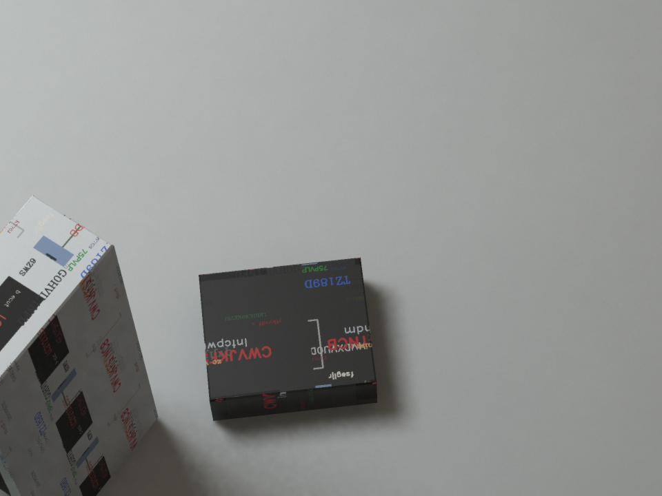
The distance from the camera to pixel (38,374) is 79.1 centimeters.
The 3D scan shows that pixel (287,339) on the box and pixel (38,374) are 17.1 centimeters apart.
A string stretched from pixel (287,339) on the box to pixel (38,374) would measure 17.1 centimeters.
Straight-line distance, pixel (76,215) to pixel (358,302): 15.5 centimeters.
